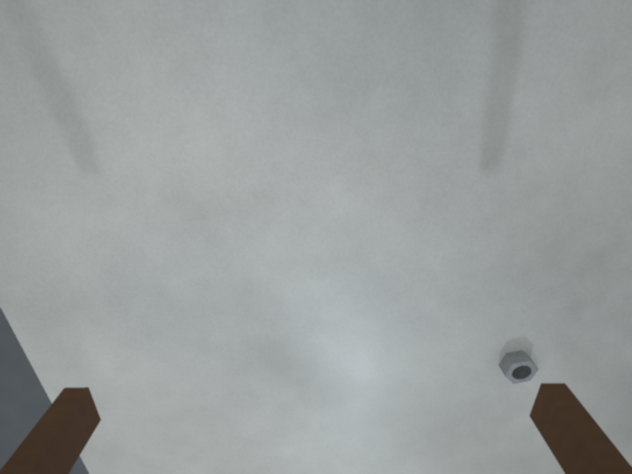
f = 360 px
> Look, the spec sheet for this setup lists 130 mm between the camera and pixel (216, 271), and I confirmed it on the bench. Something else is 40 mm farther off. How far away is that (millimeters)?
170 mm
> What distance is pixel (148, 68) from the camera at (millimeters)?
100 mm
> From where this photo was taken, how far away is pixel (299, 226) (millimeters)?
122 mm
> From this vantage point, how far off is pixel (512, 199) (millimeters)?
118 mm
